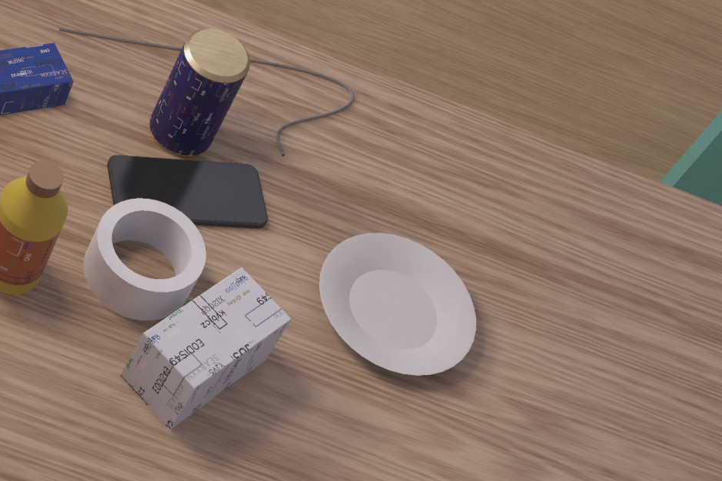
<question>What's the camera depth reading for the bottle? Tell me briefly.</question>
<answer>1.51 m.</answer>
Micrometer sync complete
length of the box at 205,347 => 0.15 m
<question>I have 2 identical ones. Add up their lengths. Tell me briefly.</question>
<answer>That would be 0.3 m.</answer>
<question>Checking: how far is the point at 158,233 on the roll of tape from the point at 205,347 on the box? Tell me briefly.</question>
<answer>I get 0.17 m.</answer>
